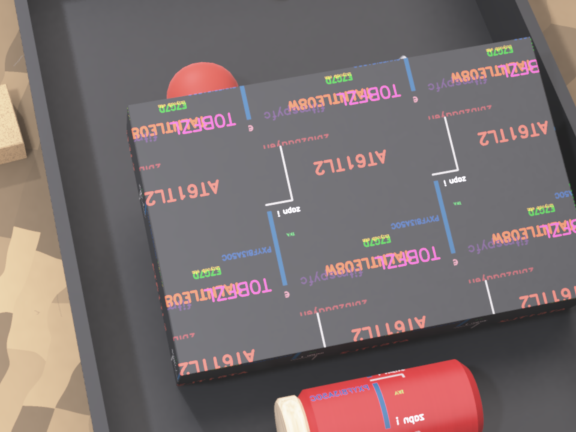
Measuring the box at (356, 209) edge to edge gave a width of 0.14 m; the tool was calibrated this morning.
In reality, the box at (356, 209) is 0.14 m wide.
